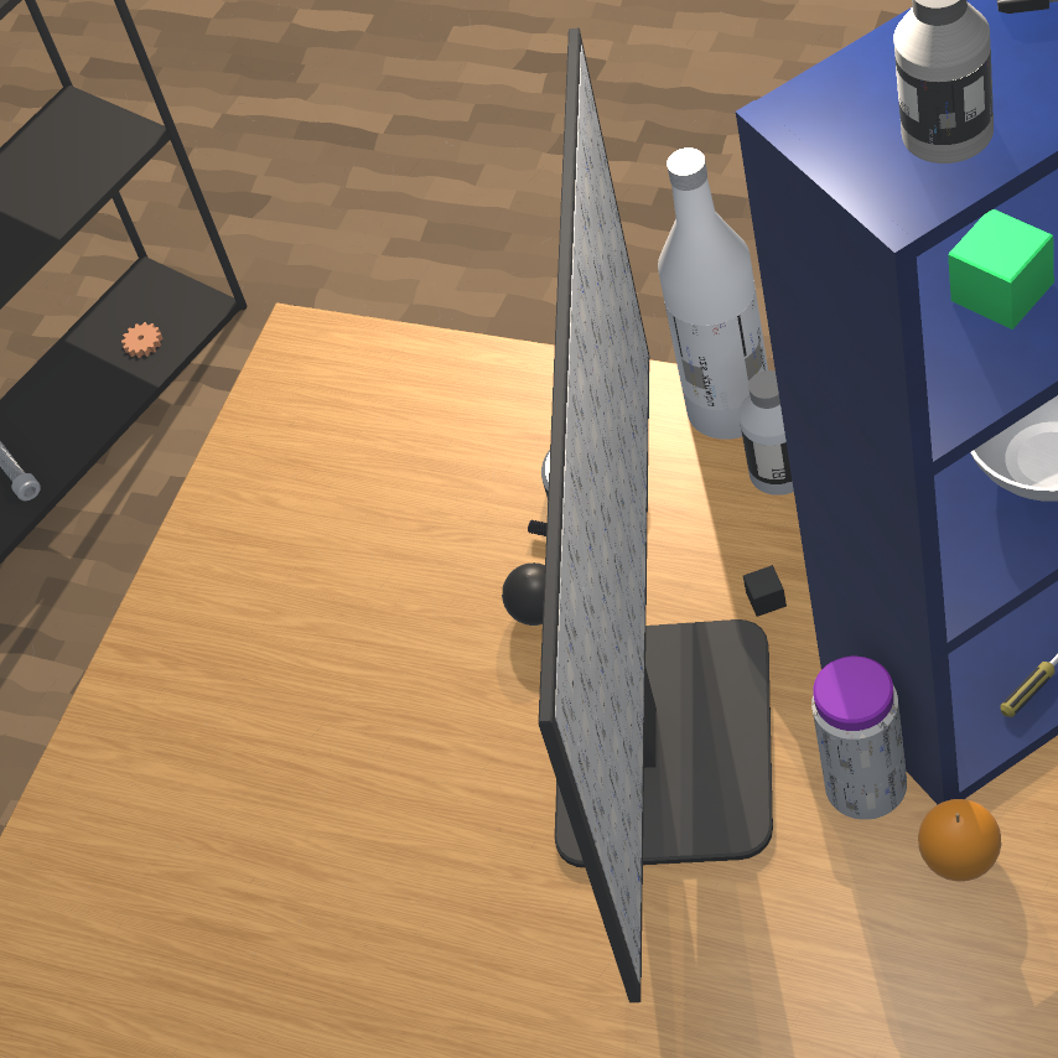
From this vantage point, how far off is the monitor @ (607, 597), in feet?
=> 5.5
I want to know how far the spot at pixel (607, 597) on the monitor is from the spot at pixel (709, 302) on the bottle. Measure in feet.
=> 1.4
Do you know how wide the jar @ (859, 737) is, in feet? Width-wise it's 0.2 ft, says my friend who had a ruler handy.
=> 0.2
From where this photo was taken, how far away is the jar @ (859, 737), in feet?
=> 5.9
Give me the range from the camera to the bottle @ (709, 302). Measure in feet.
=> 6.5
